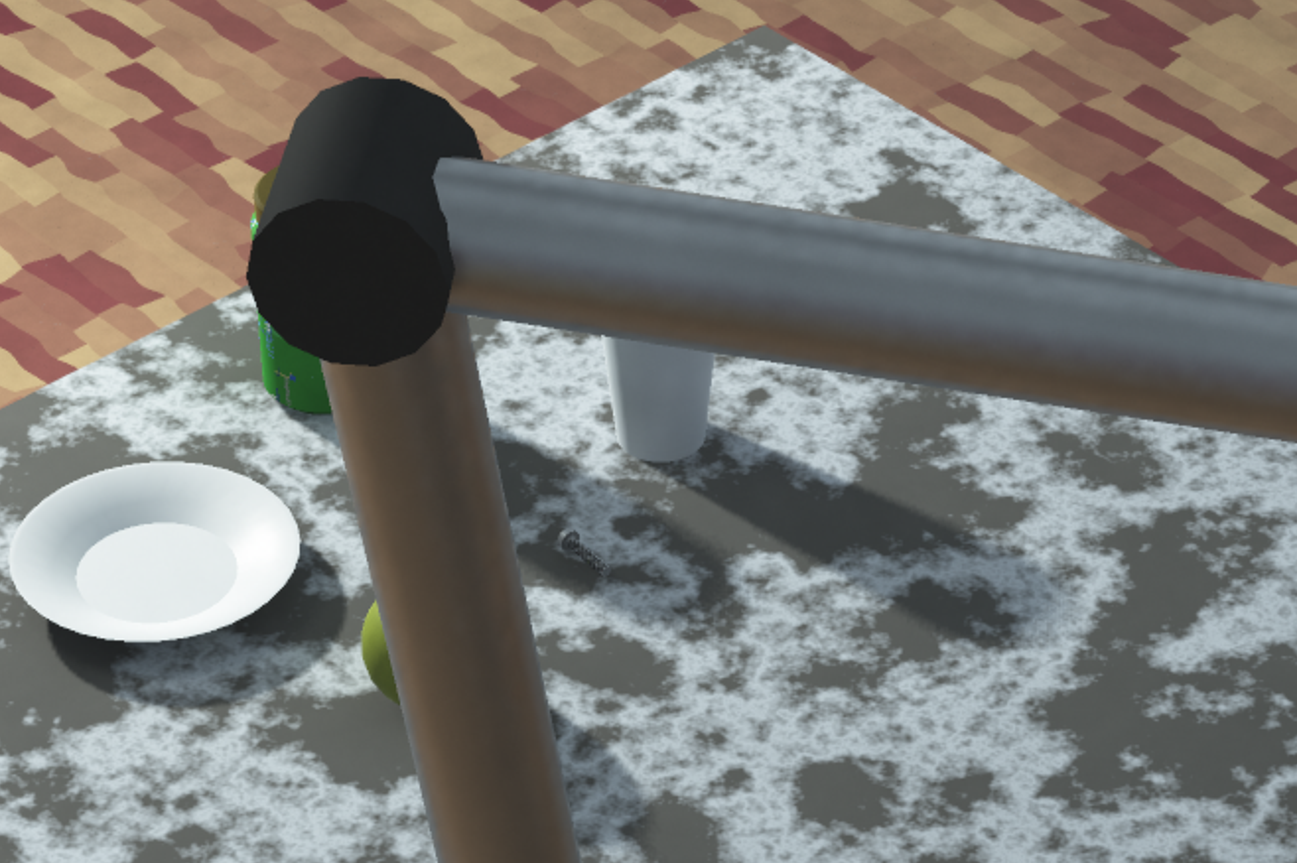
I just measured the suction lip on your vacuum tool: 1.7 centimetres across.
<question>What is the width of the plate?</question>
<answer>14 centimetres</answer>
